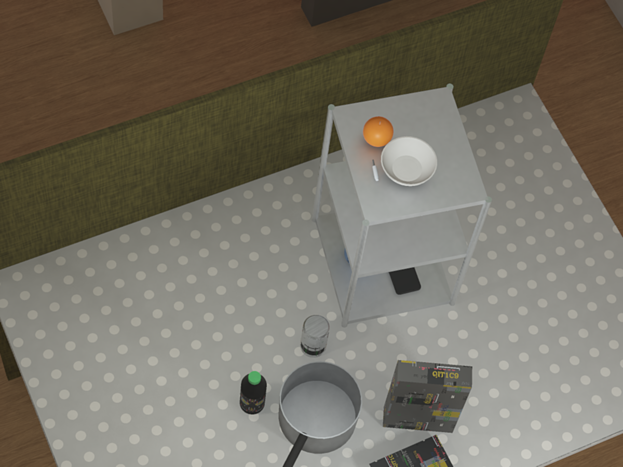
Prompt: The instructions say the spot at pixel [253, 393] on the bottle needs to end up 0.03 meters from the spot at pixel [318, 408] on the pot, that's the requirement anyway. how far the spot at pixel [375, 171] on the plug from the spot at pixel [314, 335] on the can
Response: 0.5 meters

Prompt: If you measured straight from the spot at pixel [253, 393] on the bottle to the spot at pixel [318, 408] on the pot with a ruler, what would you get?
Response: 0.21 meters

